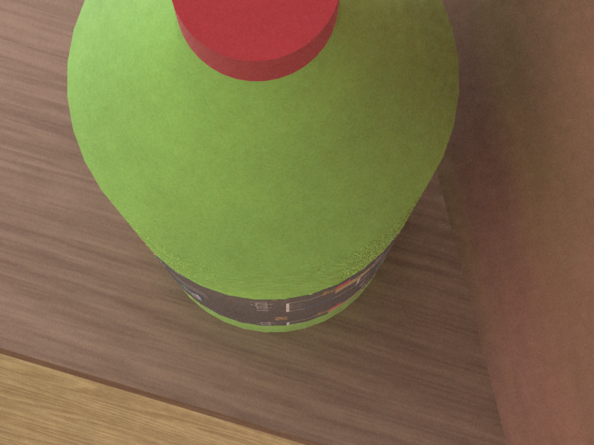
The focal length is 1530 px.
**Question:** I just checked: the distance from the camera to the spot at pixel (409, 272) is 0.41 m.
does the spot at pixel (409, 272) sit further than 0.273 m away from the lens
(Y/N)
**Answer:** Y

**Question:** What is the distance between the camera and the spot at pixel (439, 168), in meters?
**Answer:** 0.407

